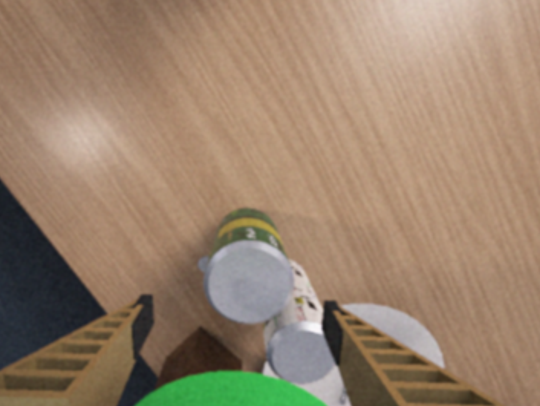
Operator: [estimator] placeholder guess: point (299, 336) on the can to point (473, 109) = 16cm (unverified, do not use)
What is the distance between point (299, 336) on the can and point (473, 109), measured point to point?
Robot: About 28cm.
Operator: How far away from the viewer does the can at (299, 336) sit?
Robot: About 22cm.
